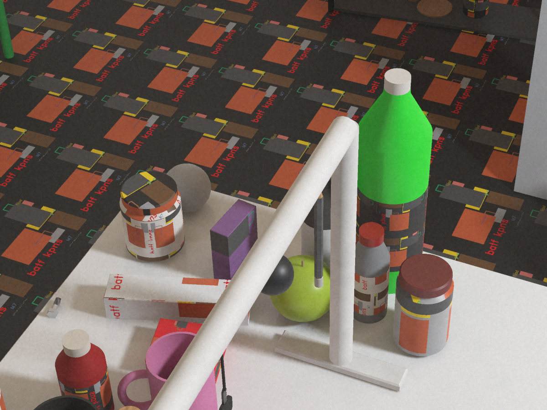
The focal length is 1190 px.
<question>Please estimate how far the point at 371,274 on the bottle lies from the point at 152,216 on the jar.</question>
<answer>Roughly 29 cm</answer>
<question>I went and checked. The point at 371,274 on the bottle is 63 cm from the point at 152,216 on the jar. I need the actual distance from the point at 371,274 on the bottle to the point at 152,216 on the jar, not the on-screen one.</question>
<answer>63 cm</answer>
